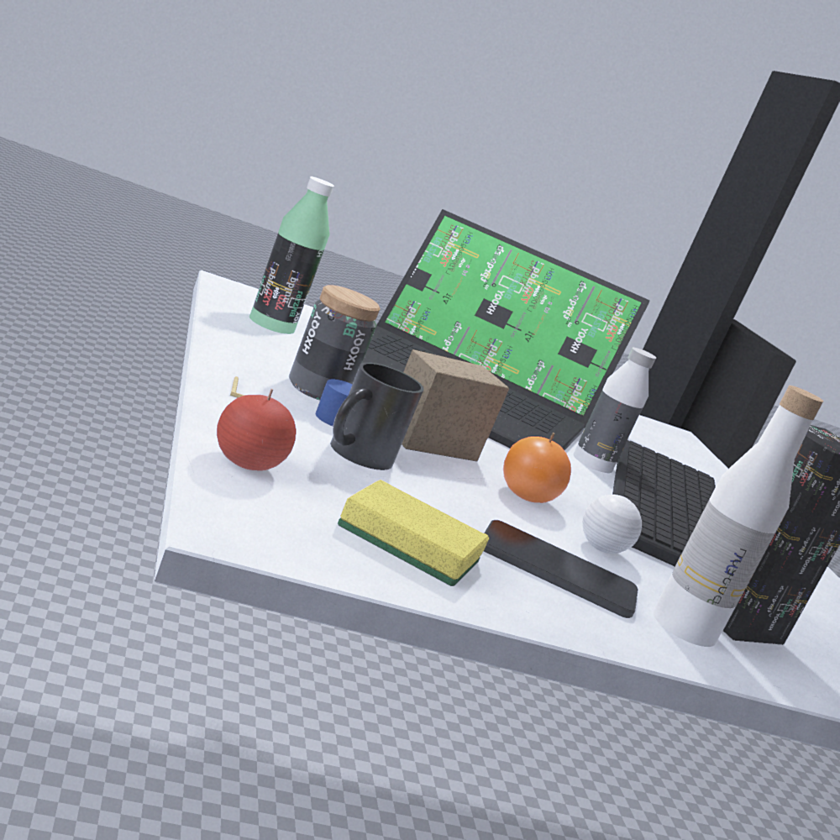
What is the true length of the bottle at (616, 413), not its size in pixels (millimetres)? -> Around 153 millimeters
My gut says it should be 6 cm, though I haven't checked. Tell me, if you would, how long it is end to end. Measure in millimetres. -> Around 153 millimeters
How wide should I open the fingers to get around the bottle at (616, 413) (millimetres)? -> Around 50 millimeters
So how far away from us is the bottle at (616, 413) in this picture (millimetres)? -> Around 1275 millimeters
